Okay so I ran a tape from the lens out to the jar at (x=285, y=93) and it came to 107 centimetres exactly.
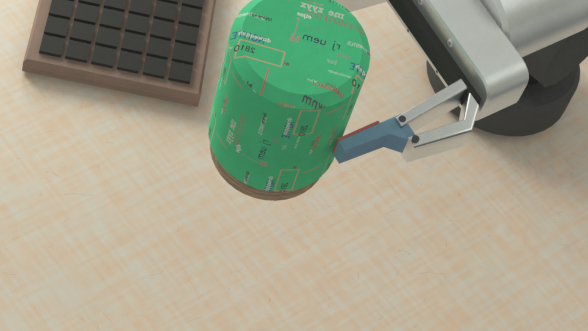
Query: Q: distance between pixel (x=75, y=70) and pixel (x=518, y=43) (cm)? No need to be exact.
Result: As the crow flies, pixel (x=75, y=70) to pixel (x=518, y=43) is 40 centimetres.
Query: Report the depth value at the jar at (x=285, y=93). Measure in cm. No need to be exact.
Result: The camera sees the jar at (x=285, y=93) at a depth of 107 centimetres.
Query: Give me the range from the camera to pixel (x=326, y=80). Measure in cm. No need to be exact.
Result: Pixel (x=326, y=80) has a depth from the camera of 108 centimetres.
